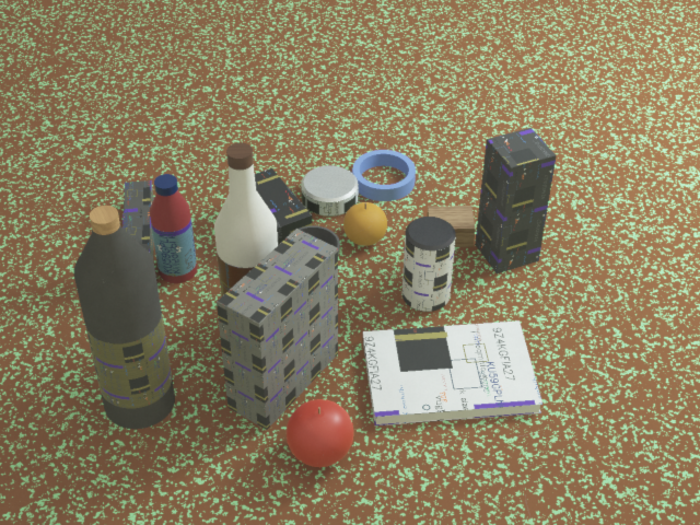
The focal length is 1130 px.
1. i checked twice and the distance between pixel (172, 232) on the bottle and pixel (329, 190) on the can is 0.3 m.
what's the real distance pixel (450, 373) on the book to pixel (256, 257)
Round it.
Approximately 0.3 m
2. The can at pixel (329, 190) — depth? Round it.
Approximately 1.9 m
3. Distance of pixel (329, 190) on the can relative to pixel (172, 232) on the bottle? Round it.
0.3 m
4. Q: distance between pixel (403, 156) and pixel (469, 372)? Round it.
Approximately 0.5 m
